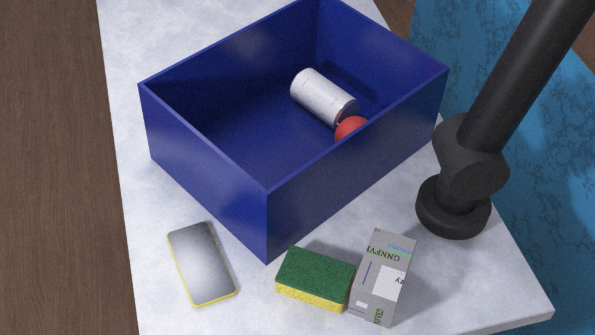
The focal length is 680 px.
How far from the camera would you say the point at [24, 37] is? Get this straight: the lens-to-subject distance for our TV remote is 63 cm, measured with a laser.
265.7 cm
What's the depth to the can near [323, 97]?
119.7 cm
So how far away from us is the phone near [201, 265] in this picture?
101.8 cm
